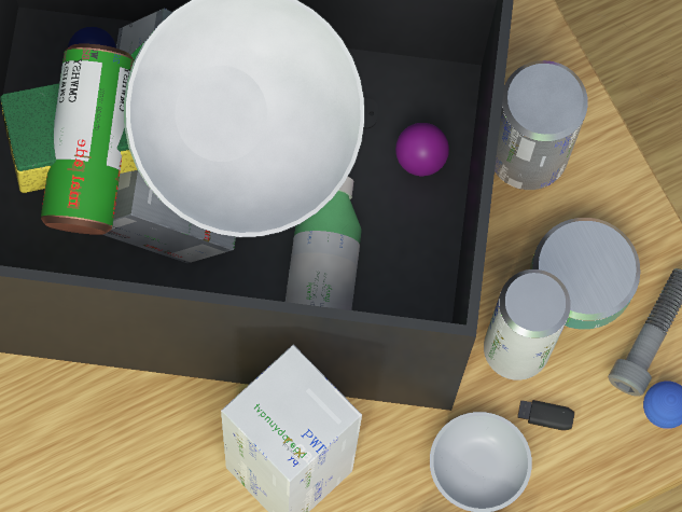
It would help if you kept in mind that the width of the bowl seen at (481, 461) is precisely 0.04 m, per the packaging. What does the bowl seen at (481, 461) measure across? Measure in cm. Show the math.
Real size ≈ 4.0 cm, as given
So the width is 4.0 cm.
